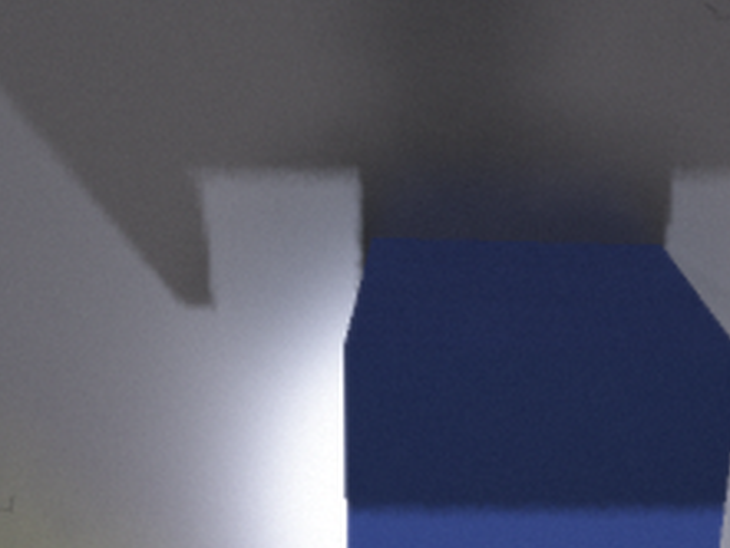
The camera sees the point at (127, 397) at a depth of 186 millimeters.
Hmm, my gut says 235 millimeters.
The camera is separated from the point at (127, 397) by 186 millimeters.
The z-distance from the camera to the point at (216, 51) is 169 millimeters.
